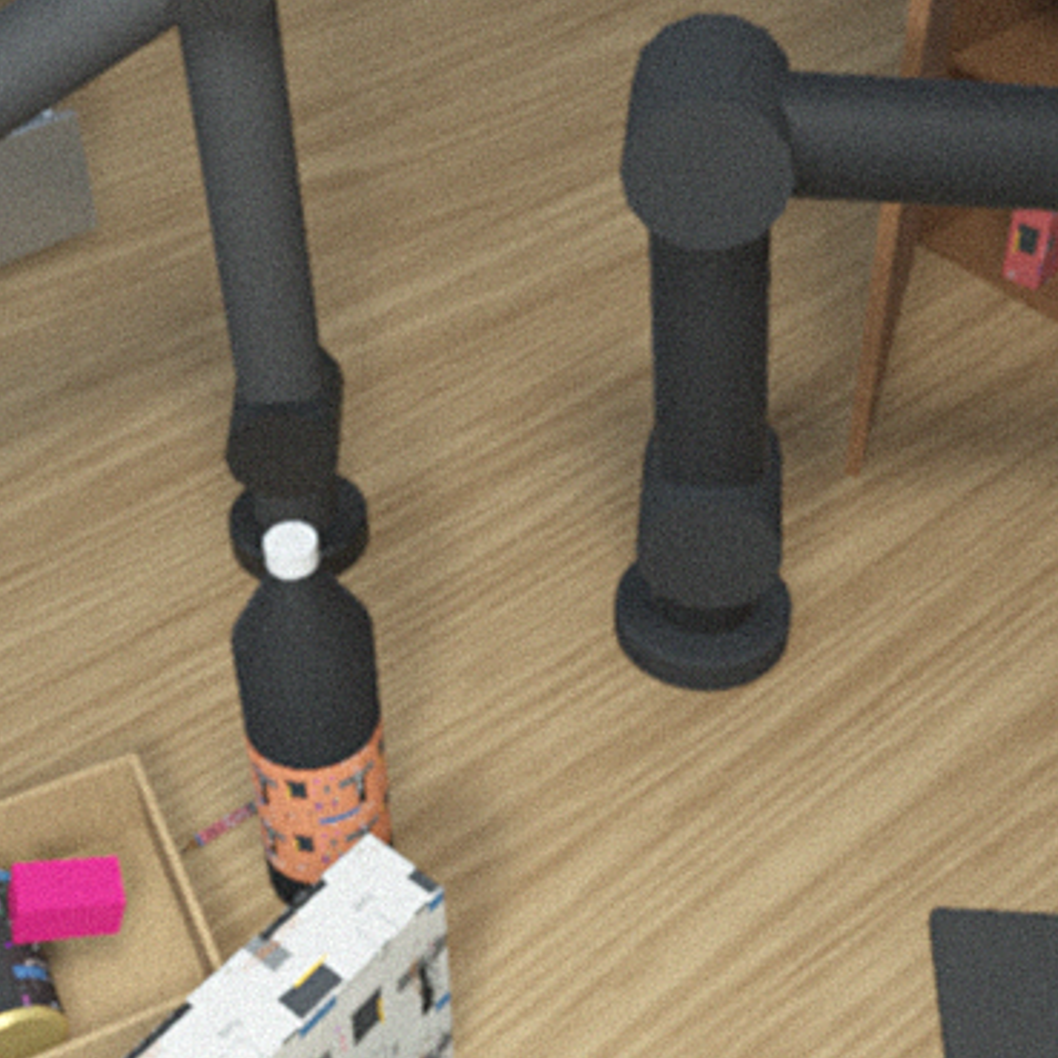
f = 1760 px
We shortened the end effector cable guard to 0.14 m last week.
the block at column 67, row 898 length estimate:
0.07 m
